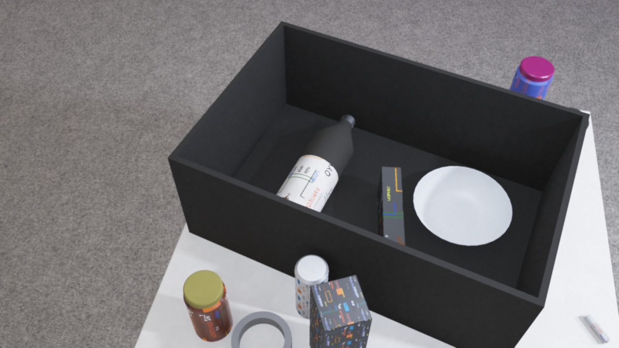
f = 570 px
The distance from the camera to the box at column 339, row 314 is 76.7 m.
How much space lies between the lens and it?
I think there's been a mix-up: it looks like 76.7 cm, not 76.7 m.

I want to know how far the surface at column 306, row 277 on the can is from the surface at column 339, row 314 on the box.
about 12.8 cm

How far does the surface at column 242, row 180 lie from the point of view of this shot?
about 116.8 cm

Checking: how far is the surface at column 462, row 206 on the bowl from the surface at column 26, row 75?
about 196.5 cm

